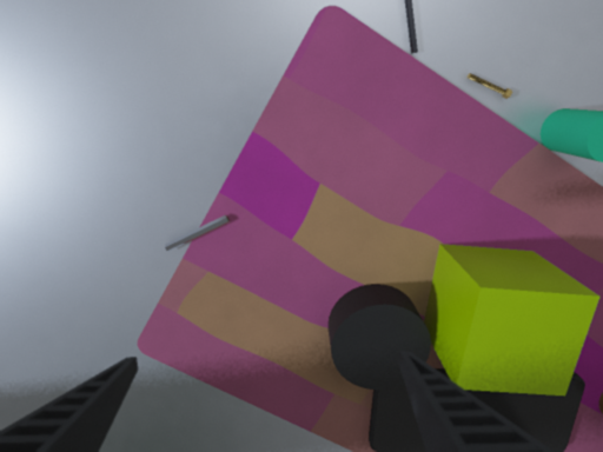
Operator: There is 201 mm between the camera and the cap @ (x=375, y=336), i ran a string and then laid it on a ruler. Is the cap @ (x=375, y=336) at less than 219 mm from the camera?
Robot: yes
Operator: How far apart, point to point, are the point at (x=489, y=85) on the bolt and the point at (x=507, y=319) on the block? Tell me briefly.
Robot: I get 103 mm.
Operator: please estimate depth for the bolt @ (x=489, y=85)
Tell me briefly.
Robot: Depth: 185 mm.
